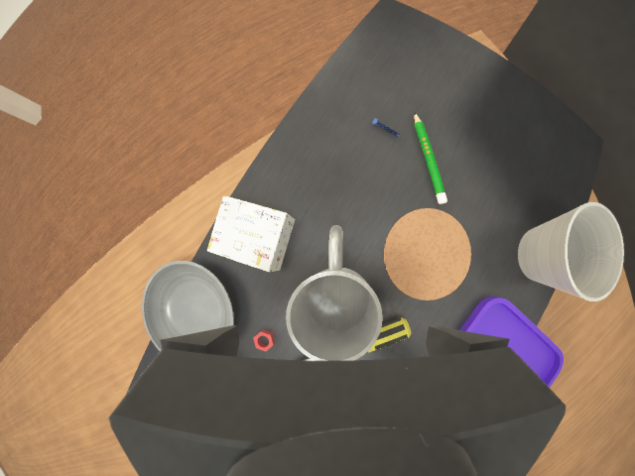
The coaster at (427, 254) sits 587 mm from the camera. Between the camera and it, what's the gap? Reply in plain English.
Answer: 587 mm from the camera.
